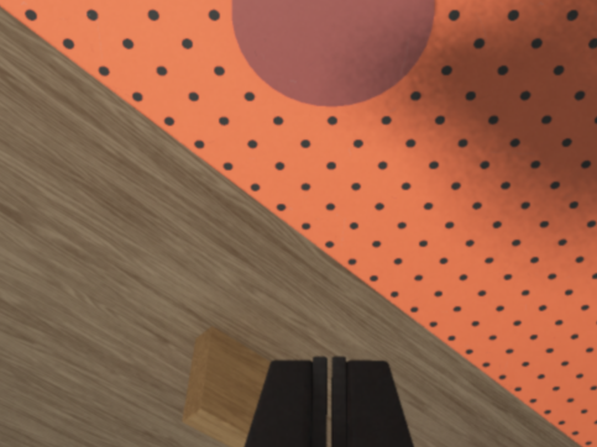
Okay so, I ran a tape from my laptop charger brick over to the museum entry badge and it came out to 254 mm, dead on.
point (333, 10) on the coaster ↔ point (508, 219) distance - 183 mm
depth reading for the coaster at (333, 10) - 341 mm
